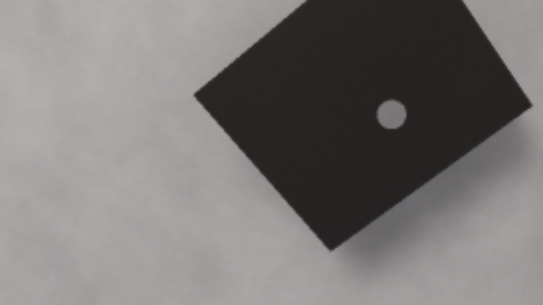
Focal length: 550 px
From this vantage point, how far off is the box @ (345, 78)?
15 in.

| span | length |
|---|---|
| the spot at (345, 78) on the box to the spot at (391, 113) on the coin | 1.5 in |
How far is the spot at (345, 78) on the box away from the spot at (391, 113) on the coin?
1.5 in.

